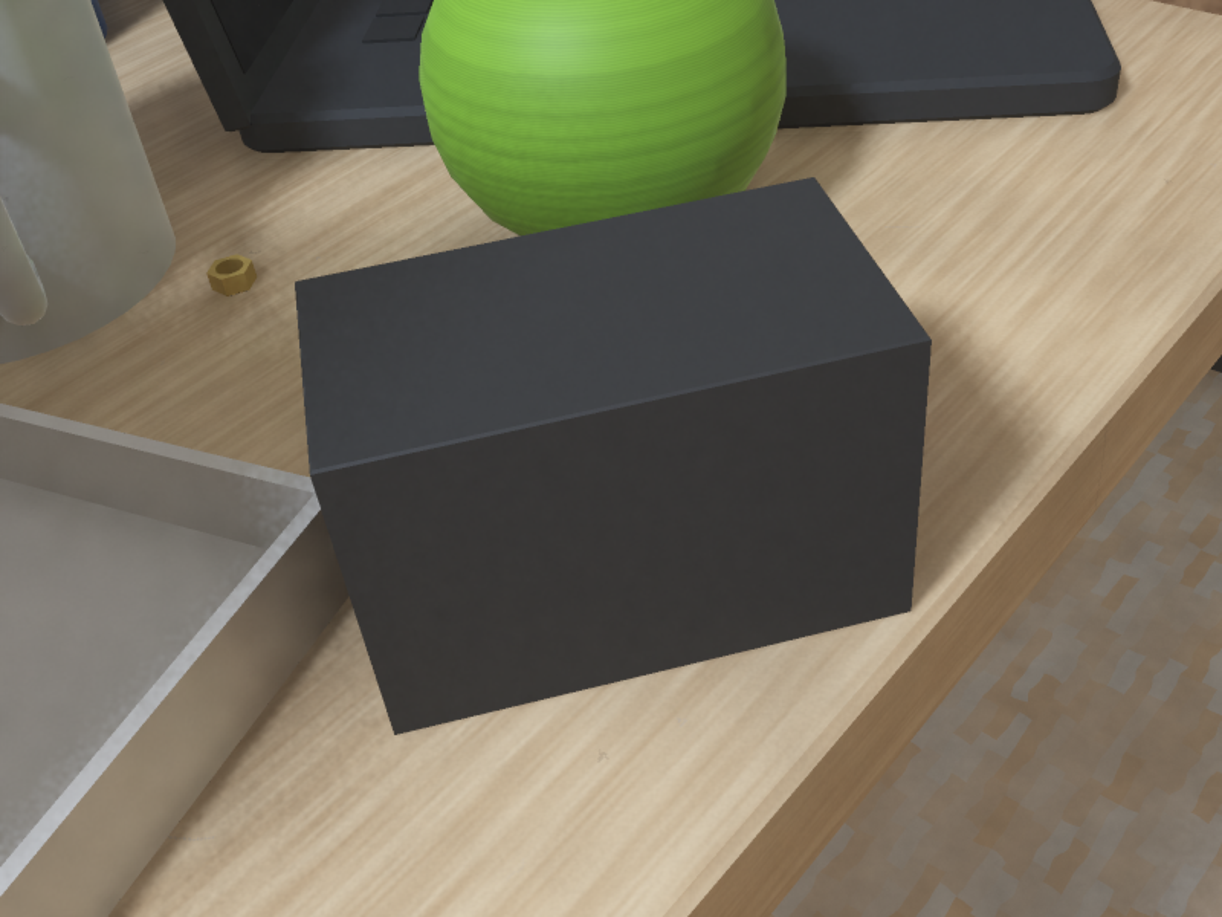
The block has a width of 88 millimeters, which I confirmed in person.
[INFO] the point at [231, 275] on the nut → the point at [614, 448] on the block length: 165 millimeters
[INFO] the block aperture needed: 88 millimeters
